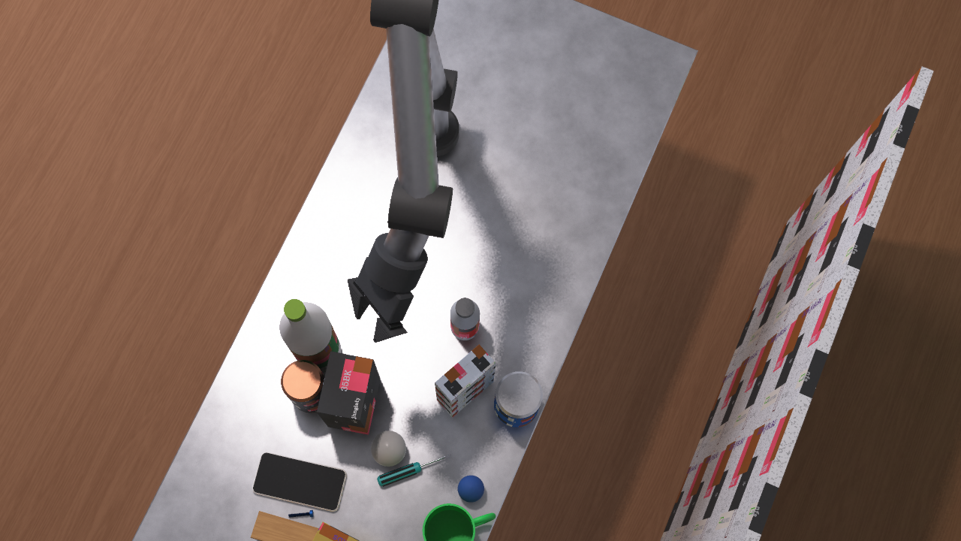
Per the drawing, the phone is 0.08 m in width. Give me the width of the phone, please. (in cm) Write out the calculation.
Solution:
Physical size ≈ 8.0 cm (your figure)
Answer: 8.0 cm
